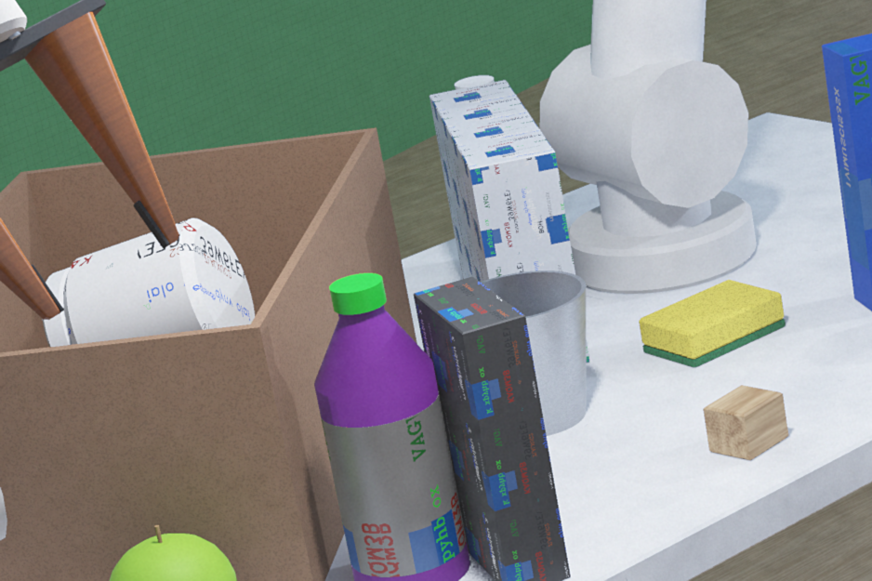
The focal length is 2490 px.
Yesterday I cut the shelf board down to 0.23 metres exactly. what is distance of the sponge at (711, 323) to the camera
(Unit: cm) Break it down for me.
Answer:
Physical size ≈ 10.1 cm
Edge pixels: (645, 352), (779, 293)
Size in the image = √((779 - 645)² + (352 - 293)²) = 146 px
Distance = focal length · physical size / size in the image = 2490 · 10.1 / 146 = 172.3 cm
